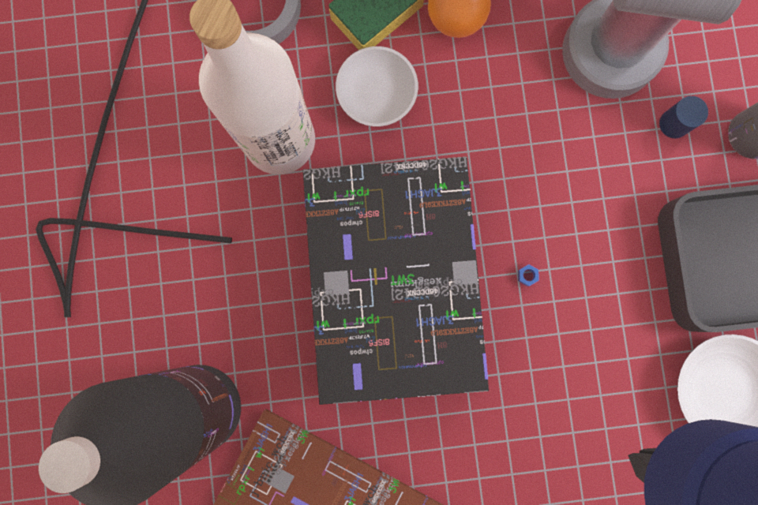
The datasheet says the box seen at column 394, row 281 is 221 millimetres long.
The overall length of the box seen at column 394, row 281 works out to 221 millimetres.
